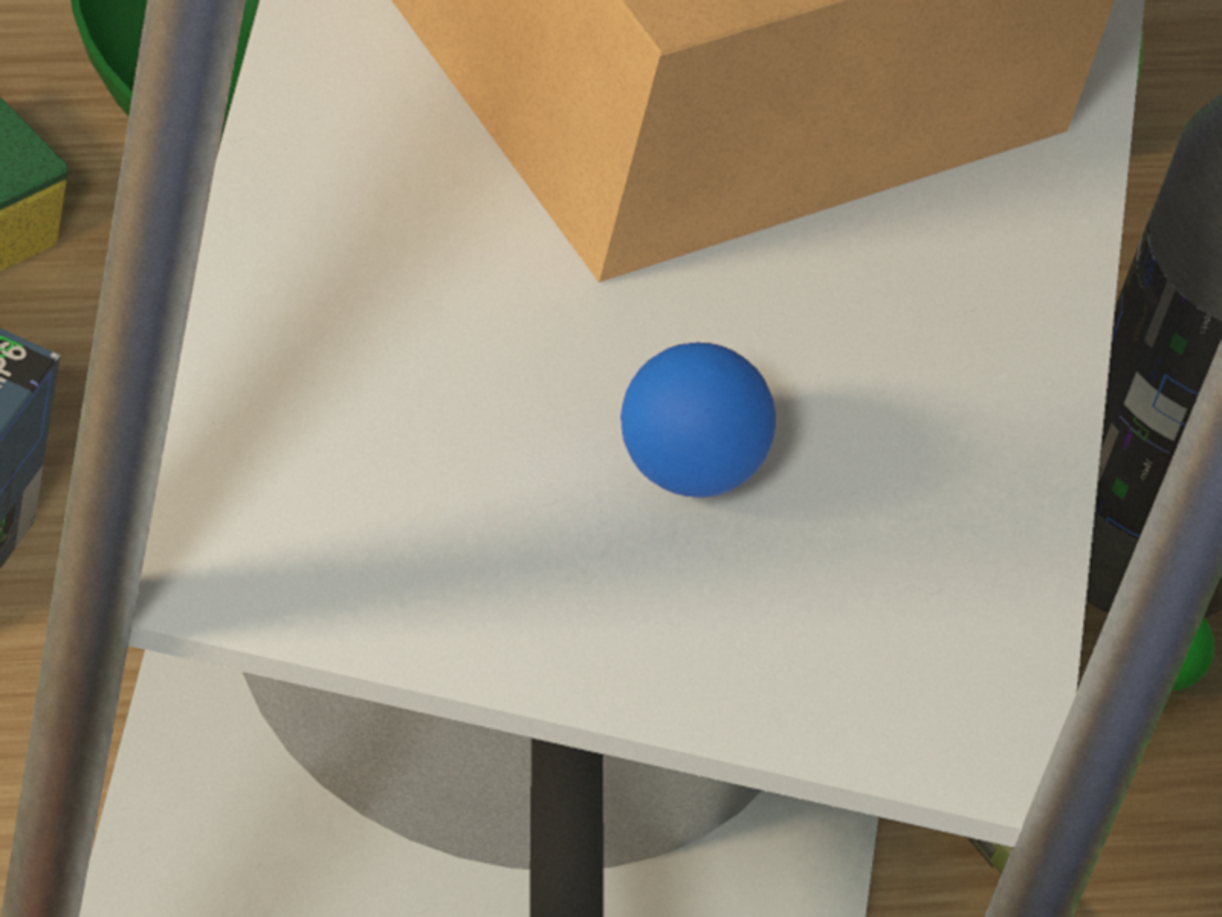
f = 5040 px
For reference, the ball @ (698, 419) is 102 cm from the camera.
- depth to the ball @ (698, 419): 102 cm
